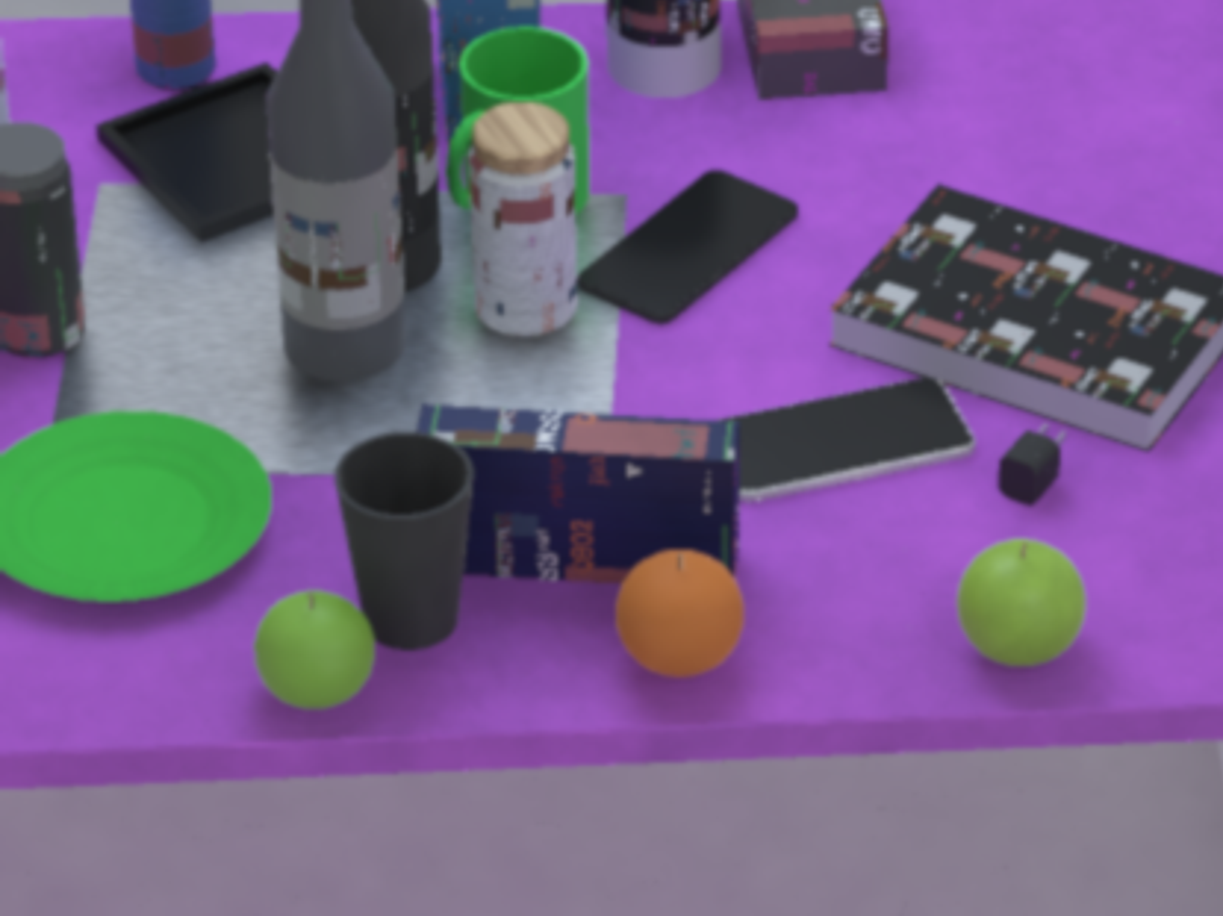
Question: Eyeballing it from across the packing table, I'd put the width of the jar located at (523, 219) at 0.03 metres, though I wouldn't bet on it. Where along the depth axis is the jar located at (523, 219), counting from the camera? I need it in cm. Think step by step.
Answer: True size ≈ 6.1 cm
Edge pixels: (473, 220), (574, 218)
Size in pixels = sqrt((574 - 473)^2 + (220 - 218)^2) = 101 px
Focal length ≈ 5350 px
Distance = focal length * true size / size in pixels = 5350 * 6.1 / 101 = 323.1 cm
